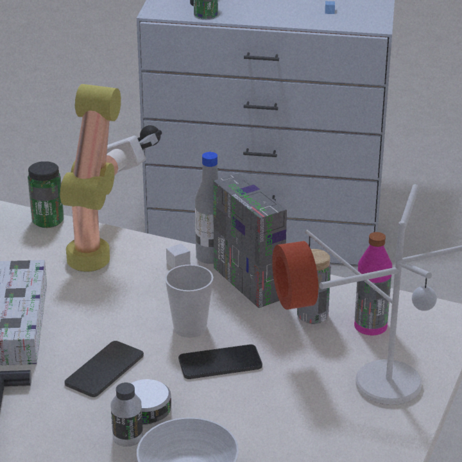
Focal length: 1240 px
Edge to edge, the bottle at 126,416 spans 5 cm.
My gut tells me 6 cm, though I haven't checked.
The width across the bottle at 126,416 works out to 5 cm.
